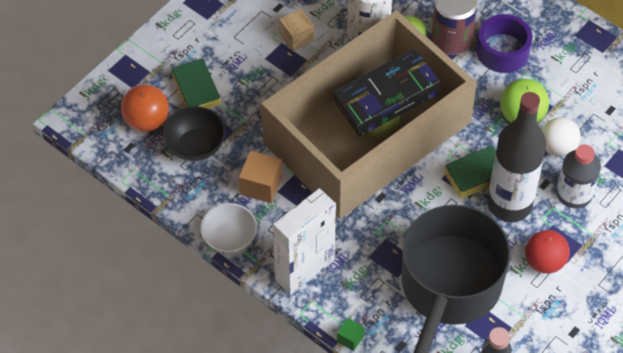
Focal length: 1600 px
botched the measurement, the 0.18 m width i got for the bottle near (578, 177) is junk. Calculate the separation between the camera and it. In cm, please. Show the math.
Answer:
Real span ≈ 6.0 cm
Edges: (560, 171), (597, 180)
Span in pixels = √((597 − 560)² + (180 − 171)²) = 38 px
Depth = focal length × real span ÷ span in pixels = 1600 × 6.0 ÷ 38 = 252.6 cm
